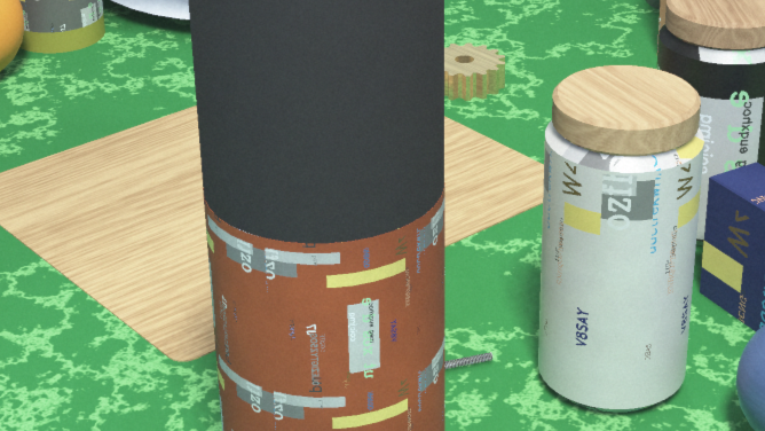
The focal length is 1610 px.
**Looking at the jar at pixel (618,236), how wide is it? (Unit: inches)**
Approx. 2.6 in

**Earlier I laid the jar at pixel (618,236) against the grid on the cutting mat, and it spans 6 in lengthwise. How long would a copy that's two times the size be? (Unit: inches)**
12 in

